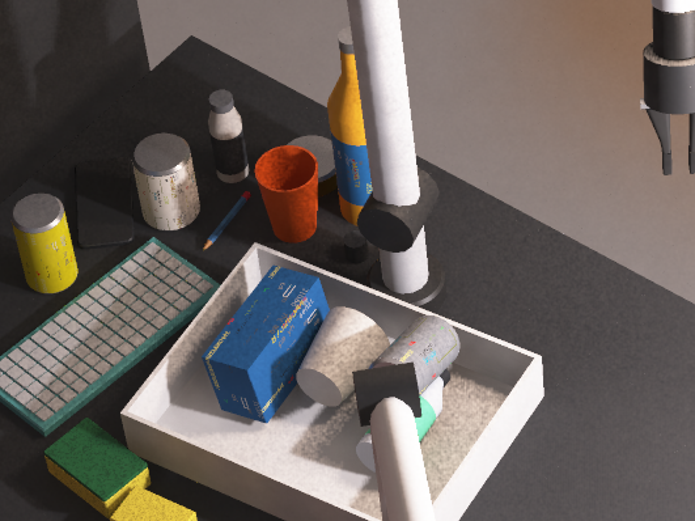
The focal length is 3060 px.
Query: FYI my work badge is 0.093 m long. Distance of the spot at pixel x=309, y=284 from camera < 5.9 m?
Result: yes
